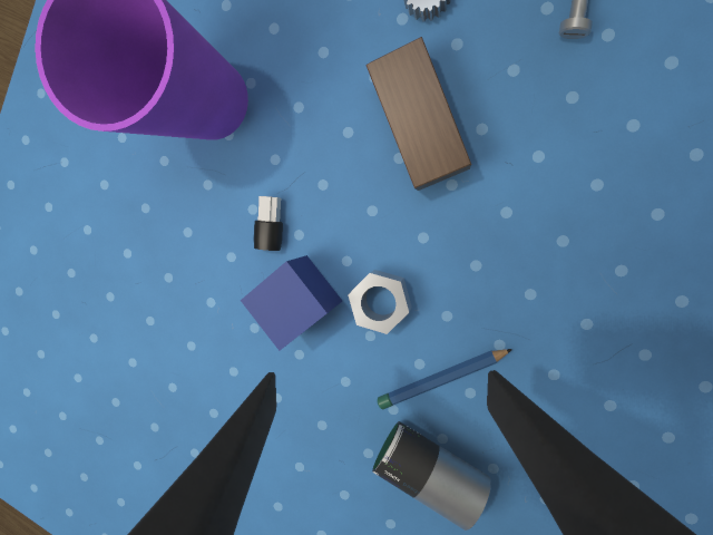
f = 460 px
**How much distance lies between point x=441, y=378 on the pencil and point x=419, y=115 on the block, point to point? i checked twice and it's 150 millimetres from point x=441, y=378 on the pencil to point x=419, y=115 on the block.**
150 millimetres

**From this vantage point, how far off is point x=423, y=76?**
236 millimetres

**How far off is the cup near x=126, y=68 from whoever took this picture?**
250 millimetres

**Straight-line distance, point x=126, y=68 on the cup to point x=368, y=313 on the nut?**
191 millimetres

